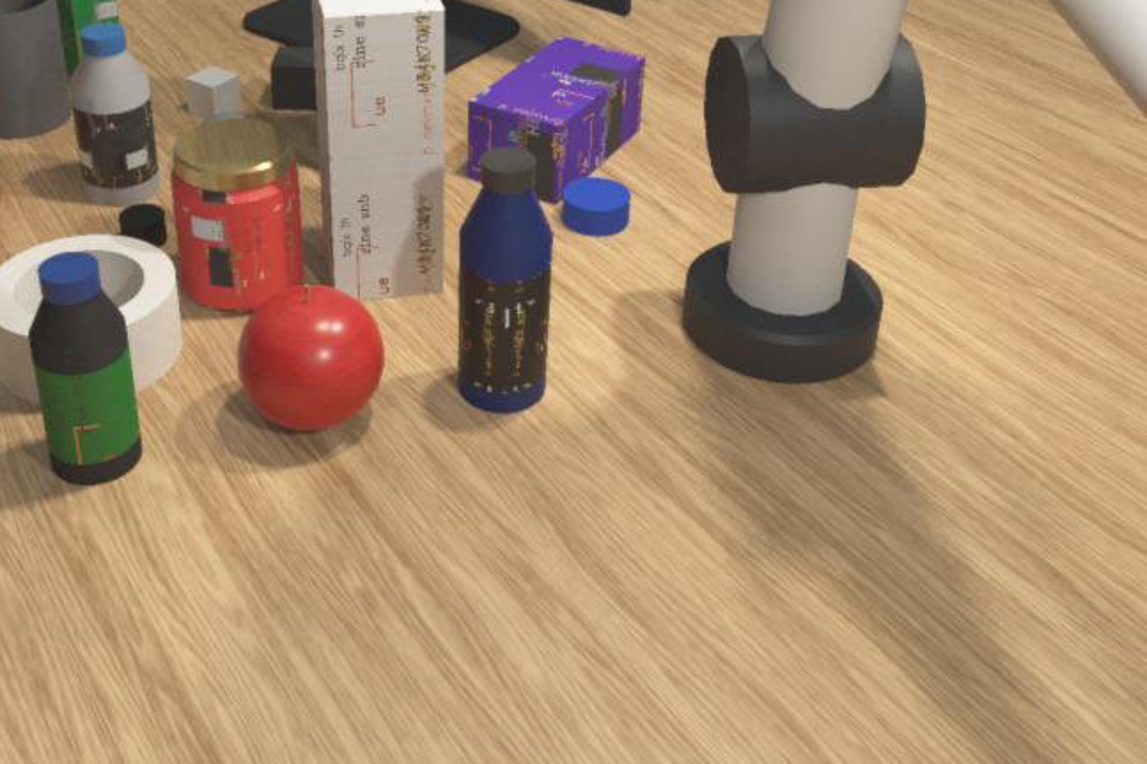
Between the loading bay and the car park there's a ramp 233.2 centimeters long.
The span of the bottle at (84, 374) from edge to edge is 4.7 centimeters.
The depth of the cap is 93.6 centimeters.
